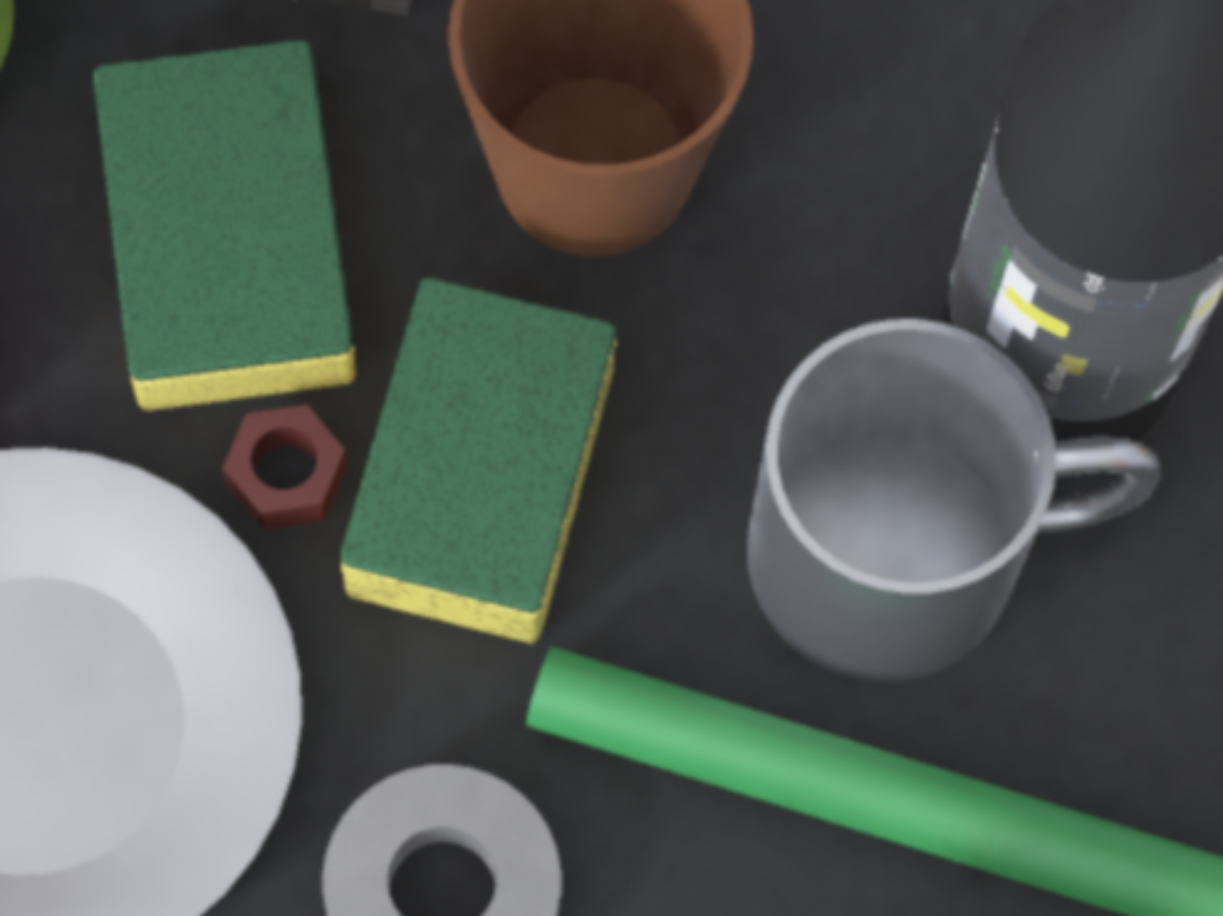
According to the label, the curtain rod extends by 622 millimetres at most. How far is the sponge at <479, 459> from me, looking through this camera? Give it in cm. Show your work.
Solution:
Real size ≈ 6.3 cm
Opposite edges: (377, 431), (580, 487)
Size in the image = √((580 − 377)² + (487 − 431)²) = 211 px
Focal length ≈ 3770 px
Depth = focal length × real size / size in the image = 3770 × 6.3 / 211 = 112.6 cm
